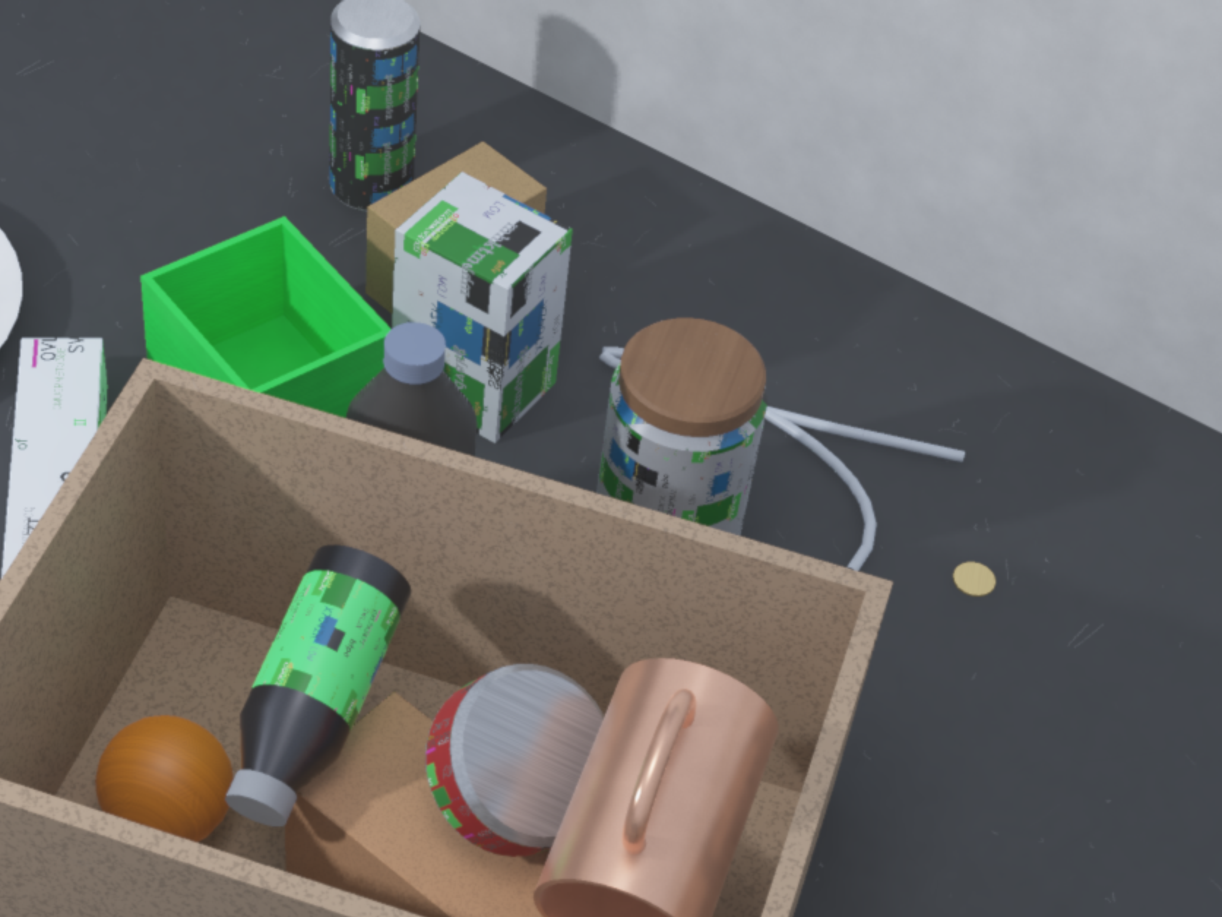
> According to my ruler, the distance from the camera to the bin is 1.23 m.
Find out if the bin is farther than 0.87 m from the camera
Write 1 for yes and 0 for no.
1
